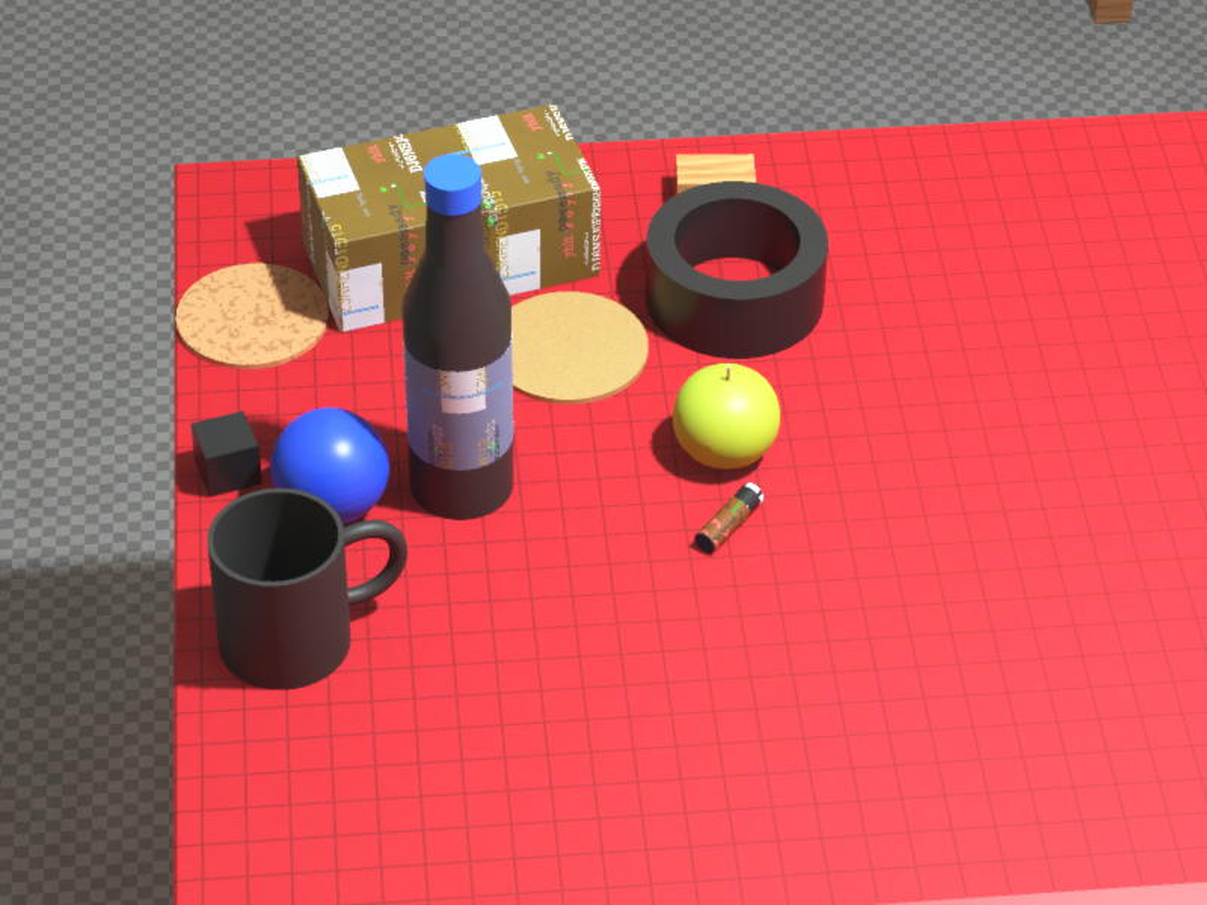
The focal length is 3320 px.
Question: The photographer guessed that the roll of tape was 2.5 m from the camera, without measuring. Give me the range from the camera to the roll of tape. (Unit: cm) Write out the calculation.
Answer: True span ≈ 10.7 cm
Endpoints: (646, 269), (826, 269)
Span in pixels = 826 − 646 = 180 px
Depth = focal length × true span / span in pixels = 3320 × 10.7 / 180 = 197.4 cm
